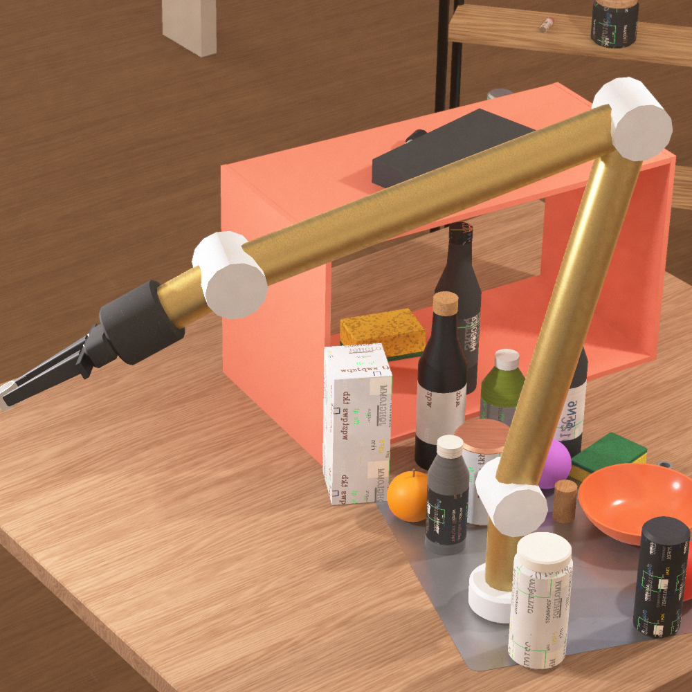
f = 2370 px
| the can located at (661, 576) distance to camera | 2.59 m |
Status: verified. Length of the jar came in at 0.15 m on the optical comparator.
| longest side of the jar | 0.15 m |
